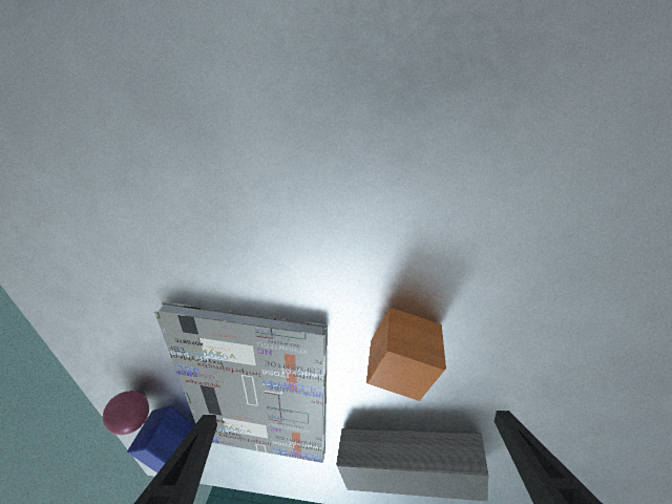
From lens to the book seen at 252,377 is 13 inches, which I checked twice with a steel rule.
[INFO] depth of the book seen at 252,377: 13 inches
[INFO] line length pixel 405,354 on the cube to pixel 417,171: 5 inches
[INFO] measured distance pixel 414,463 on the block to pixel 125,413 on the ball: 12 inches
